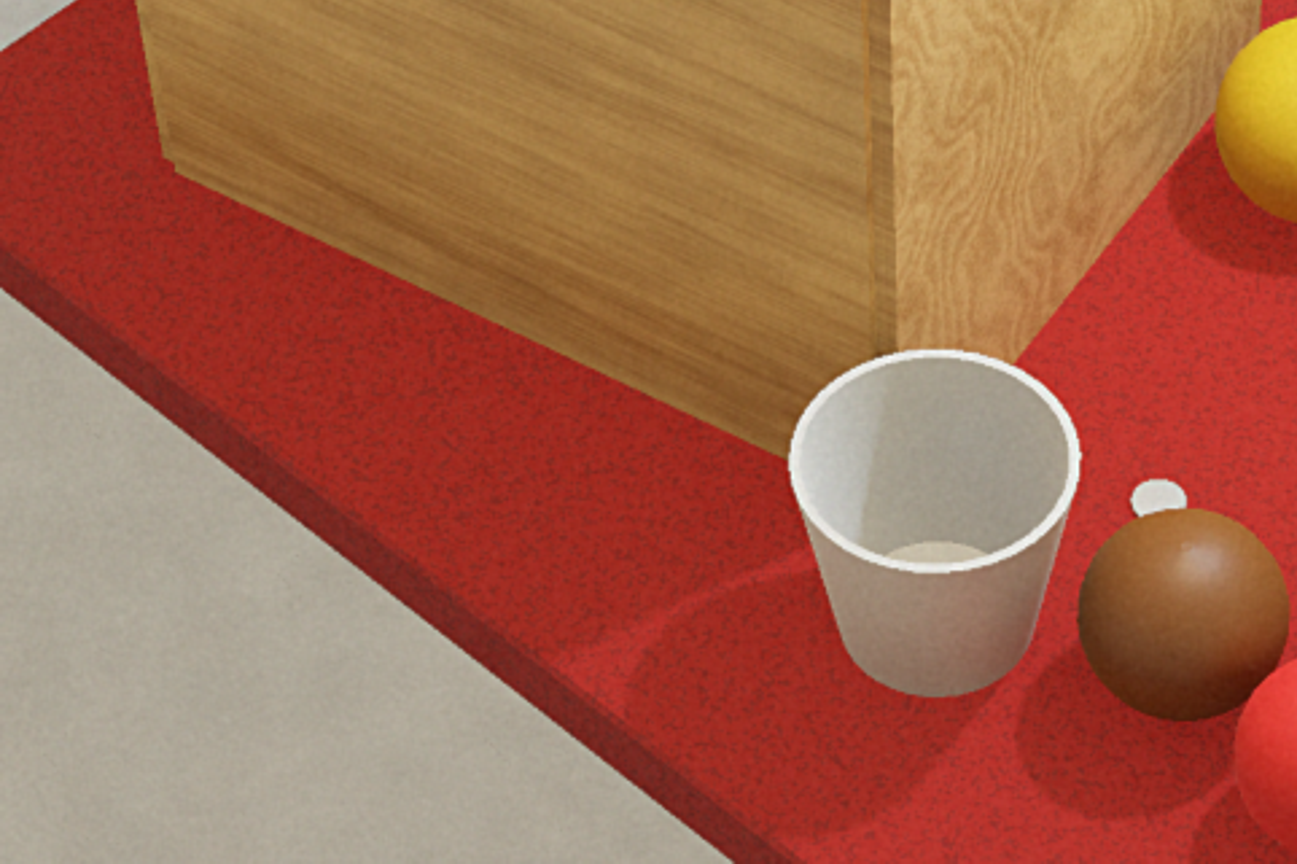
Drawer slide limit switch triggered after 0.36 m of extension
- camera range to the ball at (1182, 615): 1.54 m
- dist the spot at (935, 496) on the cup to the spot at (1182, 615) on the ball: 0.11 m
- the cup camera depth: 1.62 m
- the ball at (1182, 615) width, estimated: 0.06 m
